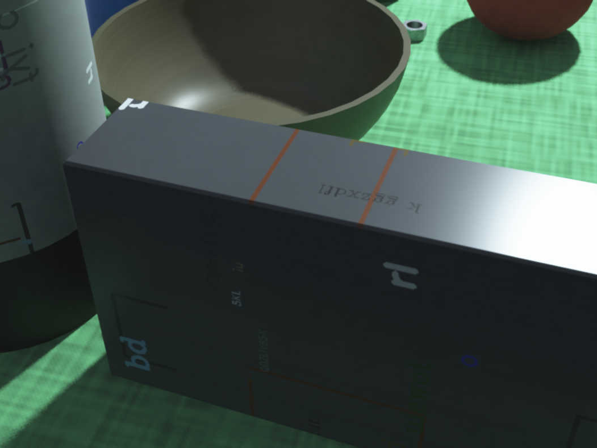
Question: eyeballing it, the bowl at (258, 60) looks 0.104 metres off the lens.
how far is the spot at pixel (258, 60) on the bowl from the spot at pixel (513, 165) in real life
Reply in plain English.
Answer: My estimate is 0.136 metres.

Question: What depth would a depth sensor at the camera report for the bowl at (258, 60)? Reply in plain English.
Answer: Around 0.41 metres.

